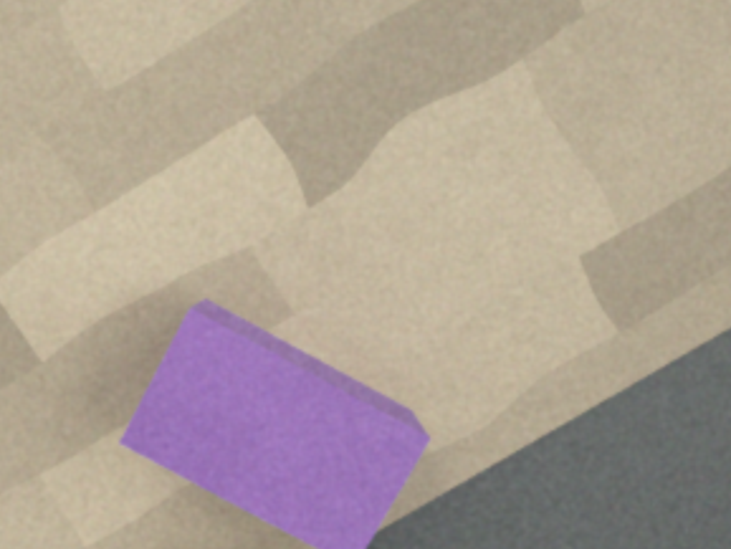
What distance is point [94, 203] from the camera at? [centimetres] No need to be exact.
24 centimetres
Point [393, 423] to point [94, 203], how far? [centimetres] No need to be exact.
11 centimetres
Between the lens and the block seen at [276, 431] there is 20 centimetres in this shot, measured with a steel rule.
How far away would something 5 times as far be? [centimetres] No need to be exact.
100 centimetres
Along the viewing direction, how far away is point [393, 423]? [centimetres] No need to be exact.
20 centimetres
